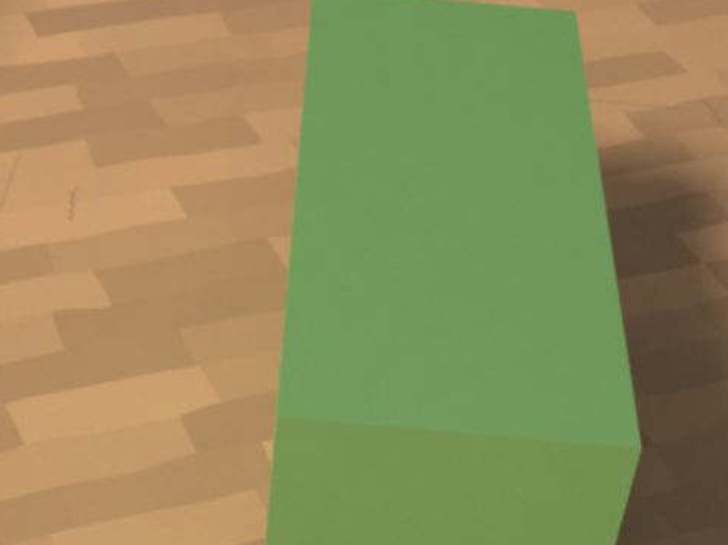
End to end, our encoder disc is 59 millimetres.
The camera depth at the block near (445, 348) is 214 millimetres.
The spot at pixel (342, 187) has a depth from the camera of 239 millimetres.
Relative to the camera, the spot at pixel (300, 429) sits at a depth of 203 millimetres.
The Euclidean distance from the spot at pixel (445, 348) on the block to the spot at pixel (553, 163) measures 45 millimetres.
